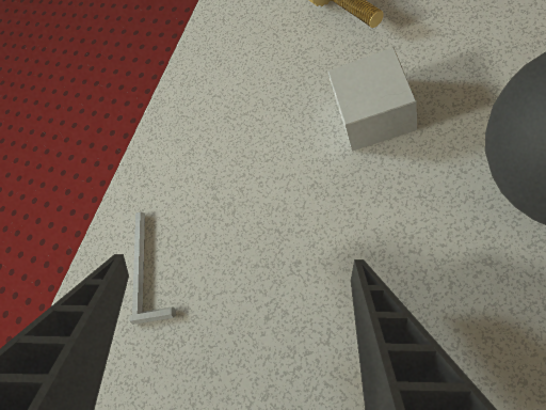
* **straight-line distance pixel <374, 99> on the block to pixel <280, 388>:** 11 cm
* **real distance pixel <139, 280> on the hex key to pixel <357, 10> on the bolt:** 15 cm
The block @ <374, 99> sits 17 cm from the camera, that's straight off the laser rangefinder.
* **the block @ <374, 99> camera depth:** 17 cm
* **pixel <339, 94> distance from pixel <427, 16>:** 7 cm
